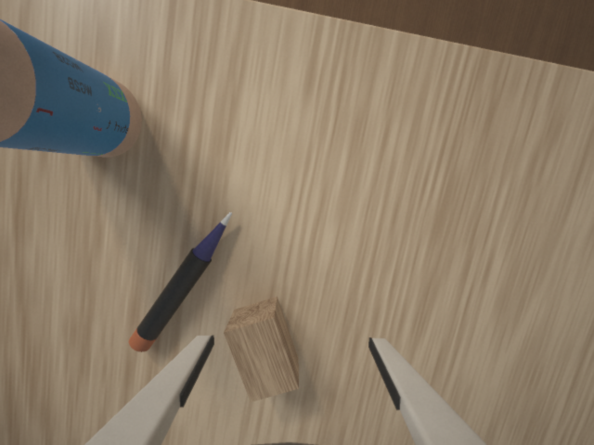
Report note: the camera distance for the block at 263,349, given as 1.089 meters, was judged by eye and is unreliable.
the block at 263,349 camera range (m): 0.199
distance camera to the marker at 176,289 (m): 0.21
